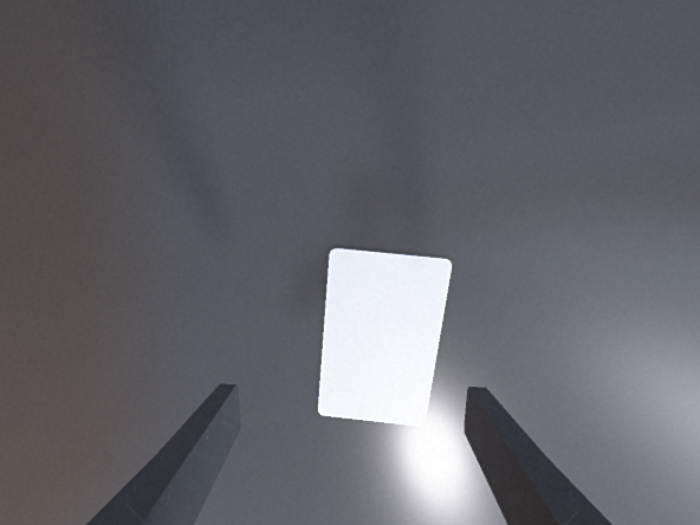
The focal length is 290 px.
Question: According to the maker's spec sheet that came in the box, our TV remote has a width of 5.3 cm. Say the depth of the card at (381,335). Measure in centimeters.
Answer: 13.7 cm

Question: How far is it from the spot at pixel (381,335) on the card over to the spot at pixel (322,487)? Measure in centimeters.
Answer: 9.6 cm

